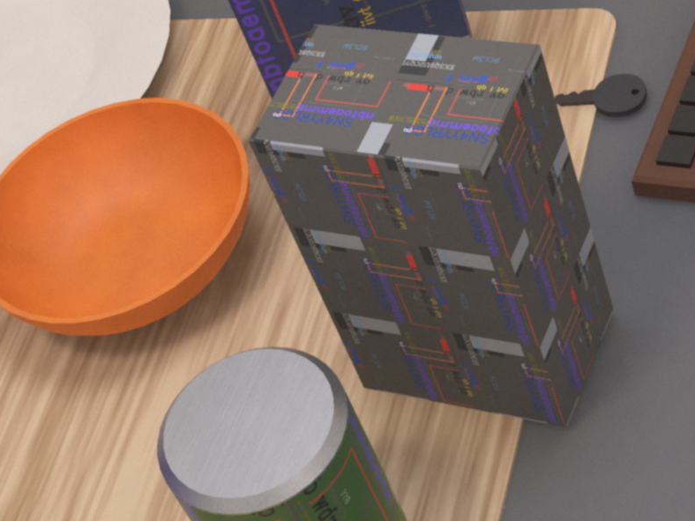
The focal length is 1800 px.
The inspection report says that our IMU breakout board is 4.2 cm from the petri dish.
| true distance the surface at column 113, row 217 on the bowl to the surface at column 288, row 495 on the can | 30.4 cm |
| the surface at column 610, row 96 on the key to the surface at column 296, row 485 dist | 31.1 cm |
